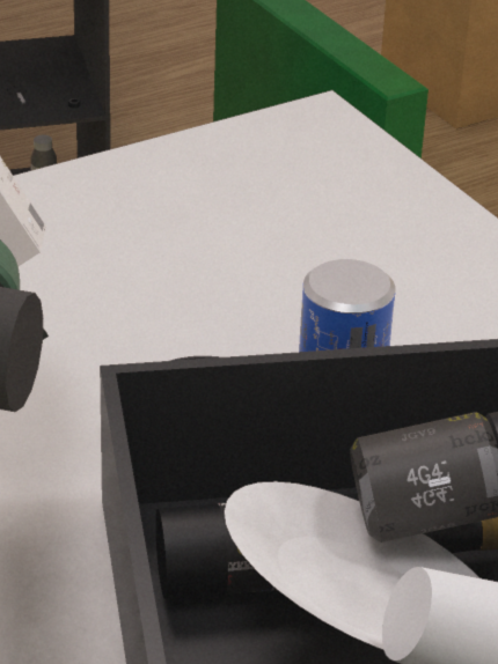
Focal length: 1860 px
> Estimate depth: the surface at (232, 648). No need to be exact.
about 119cm
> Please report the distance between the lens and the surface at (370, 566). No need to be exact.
about 117cm
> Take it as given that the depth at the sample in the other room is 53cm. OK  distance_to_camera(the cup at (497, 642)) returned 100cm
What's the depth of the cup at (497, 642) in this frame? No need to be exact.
100cm
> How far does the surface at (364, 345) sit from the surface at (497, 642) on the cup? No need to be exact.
about 36cm
